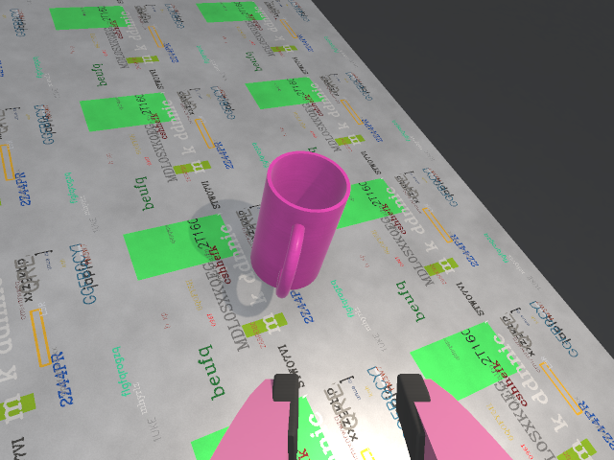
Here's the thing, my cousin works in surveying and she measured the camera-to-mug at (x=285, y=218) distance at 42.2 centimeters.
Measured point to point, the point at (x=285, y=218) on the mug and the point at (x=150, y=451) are 20.8 centimeters apart.
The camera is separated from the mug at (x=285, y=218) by 42.2 centimeters.
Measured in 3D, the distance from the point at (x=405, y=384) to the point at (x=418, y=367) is 34.7 centimeters.
